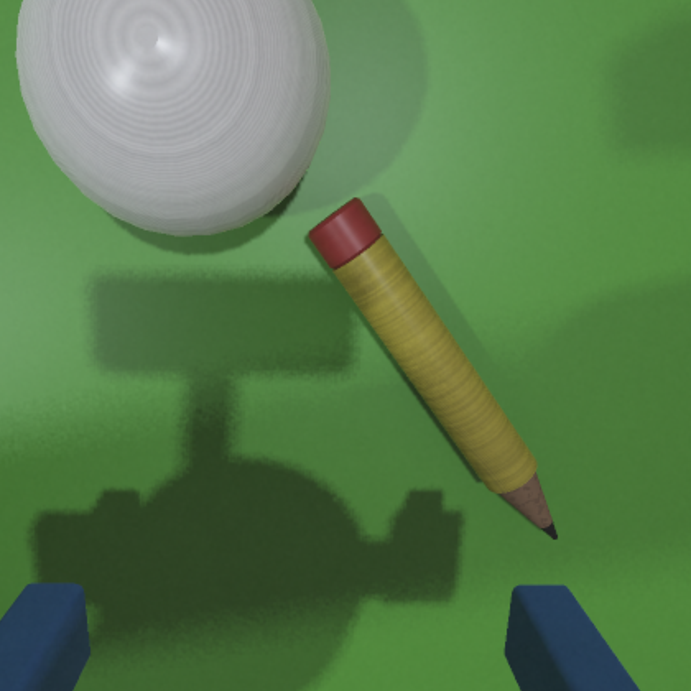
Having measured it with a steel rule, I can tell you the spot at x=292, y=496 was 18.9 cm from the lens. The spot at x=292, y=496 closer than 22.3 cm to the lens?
Yes.
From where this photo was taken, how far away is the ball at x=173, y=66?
Approx. 9.8 cm.
